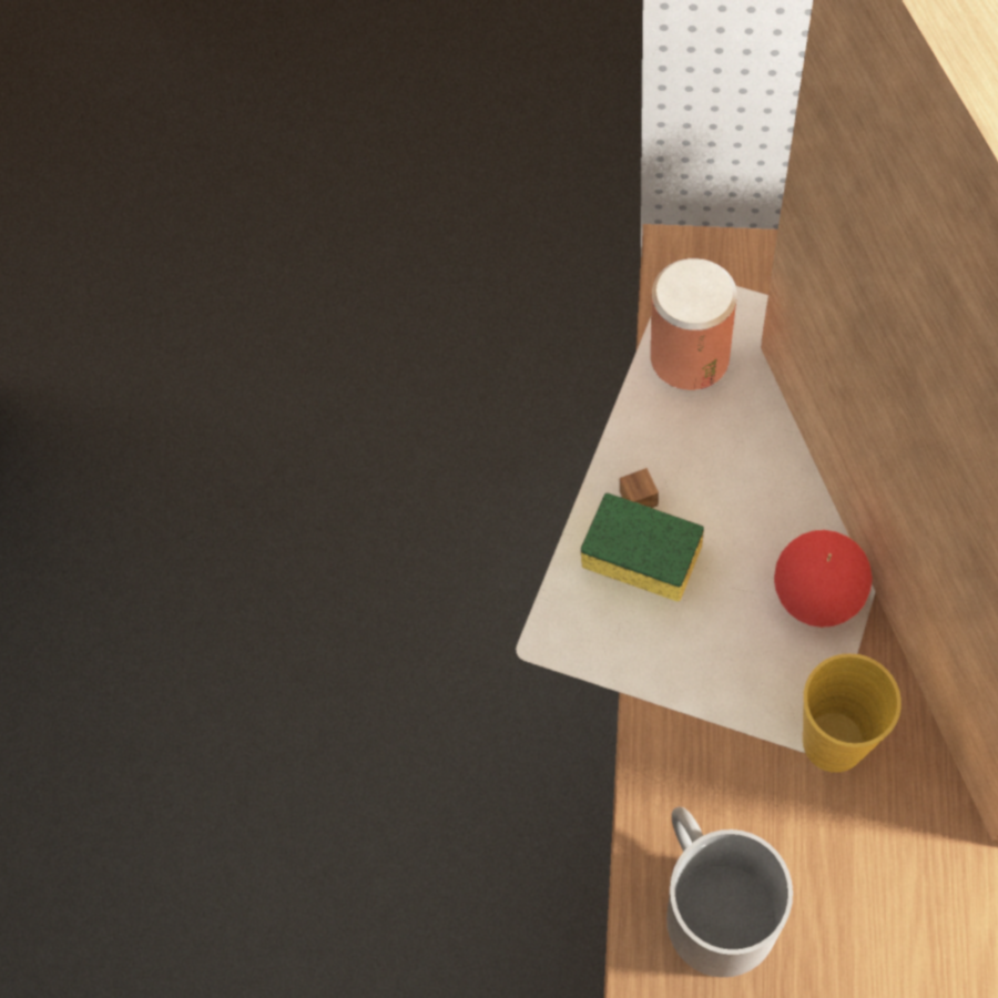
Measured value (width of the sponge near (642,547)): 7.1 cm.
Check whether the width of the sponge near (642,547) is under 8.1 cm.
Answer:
Yes
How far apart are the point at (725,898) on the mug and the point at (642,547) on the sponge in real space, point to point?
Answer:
Approximately 22.1 cm
